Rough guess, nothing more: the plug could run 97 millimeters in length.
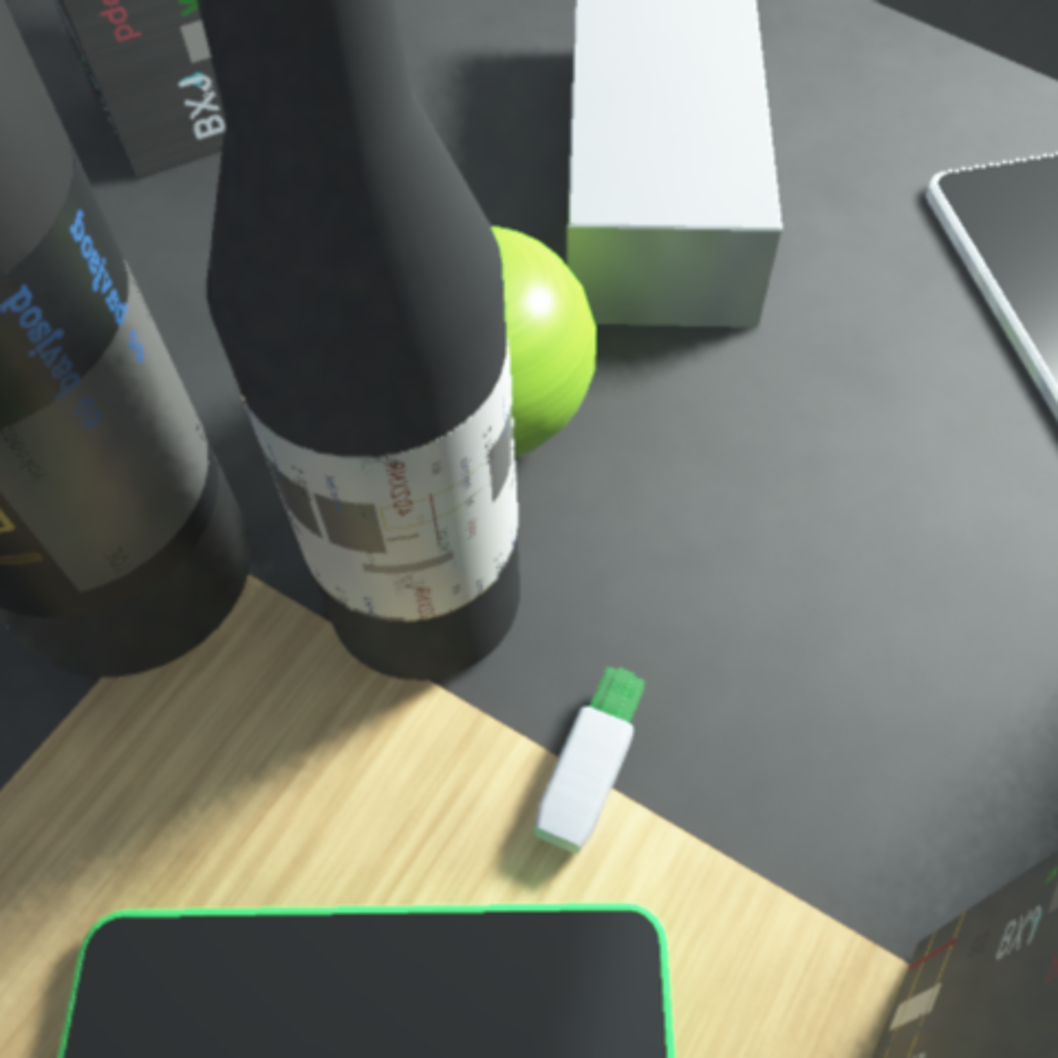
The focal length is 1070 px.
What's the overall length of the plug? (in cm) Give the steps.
Distance ≈ 29.6 cm
Edges: (556, 842), (627, 671)
Span in the image = √((627 - 556)² + (842 - 671)²) = 185 px
Real span = distance · span in the image / focal length = 29.6 · 185 / 1070 = 5.1 cm
